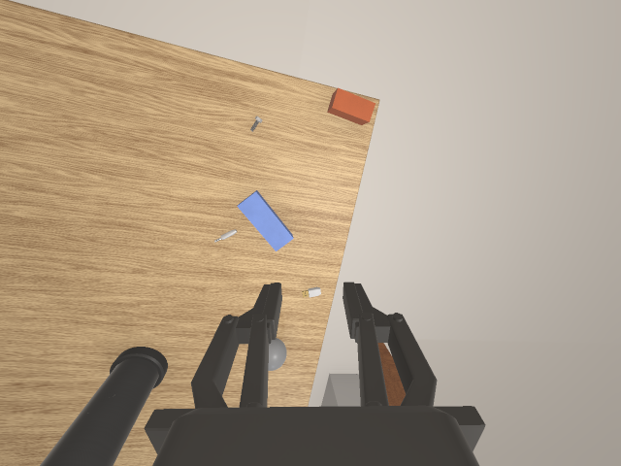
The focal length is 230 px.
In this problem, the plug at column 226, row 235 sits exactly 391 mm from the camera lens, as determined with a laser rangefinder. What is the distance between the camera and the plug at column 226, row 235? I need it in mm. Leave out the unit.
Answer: 391
